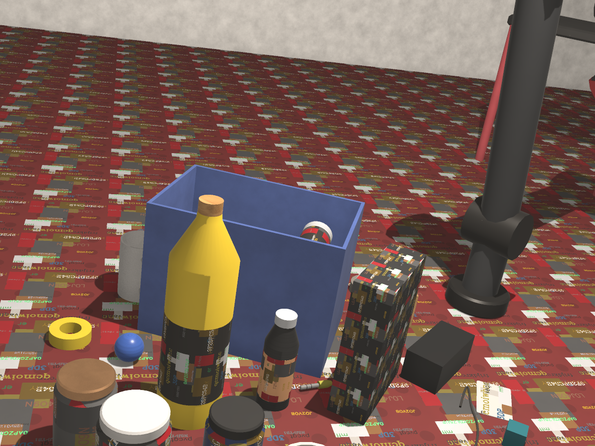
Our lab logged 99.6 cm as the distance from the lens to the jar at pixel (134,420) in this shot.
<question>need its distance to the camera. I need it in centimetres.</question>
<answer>99.6 cm.</answer>
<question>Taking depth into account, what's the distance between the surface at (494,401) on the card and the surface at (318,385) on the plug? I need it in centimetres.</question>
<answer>Approx. 38.8 cm.</answer>
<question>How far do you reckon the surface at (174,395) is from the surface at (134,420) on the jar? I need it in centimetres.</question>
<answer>Approx. 27.9 cm.</answer>
